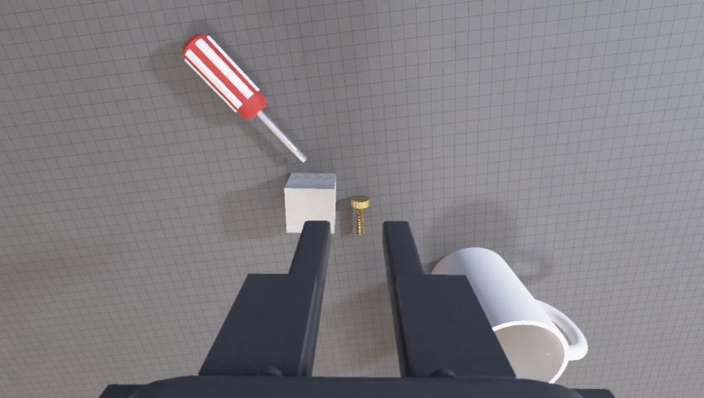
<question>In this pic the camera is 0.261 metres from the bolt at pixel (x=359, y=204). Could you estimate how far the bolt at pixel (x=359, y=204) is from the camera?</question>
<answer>0.261 metres</answer>
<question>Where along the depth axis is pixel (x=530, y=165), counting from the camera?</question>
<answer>0.266 metres</answer>
